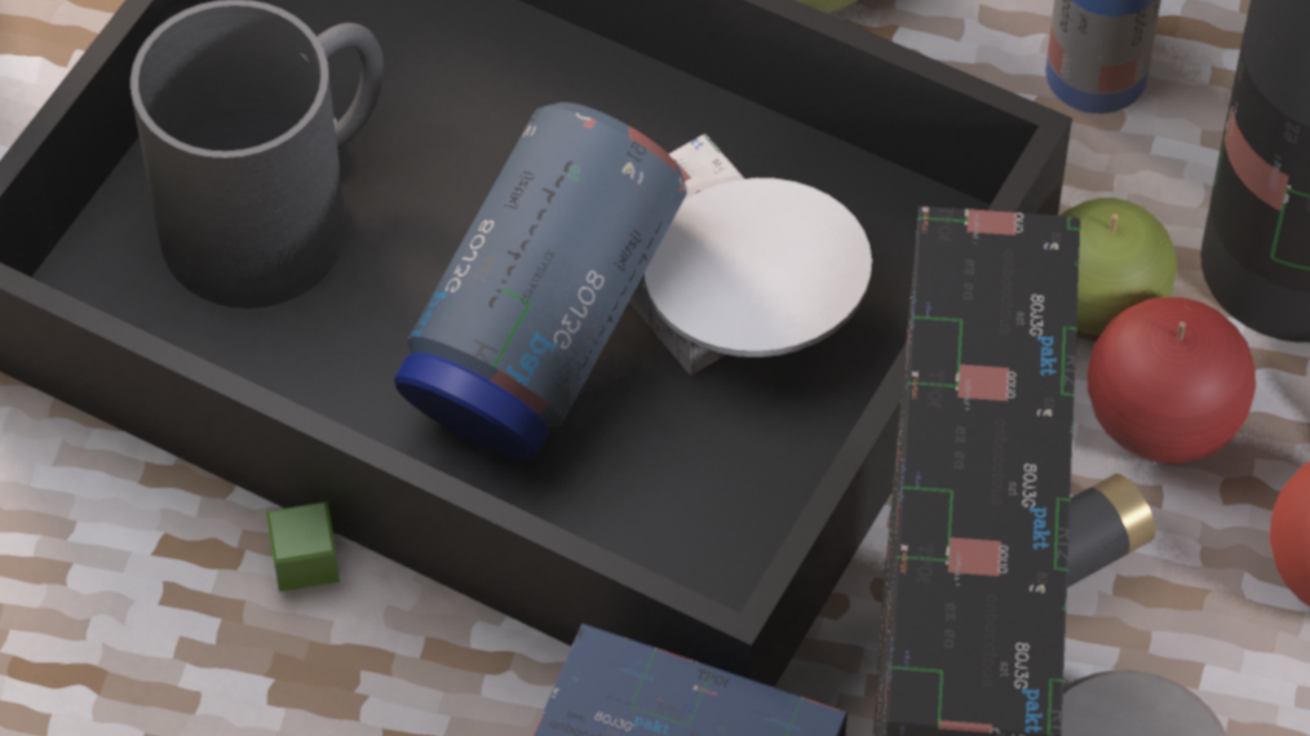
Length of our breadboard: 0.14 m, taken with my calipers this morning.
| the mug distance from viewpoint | 1.79 m |
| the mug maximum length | 0.14 m |
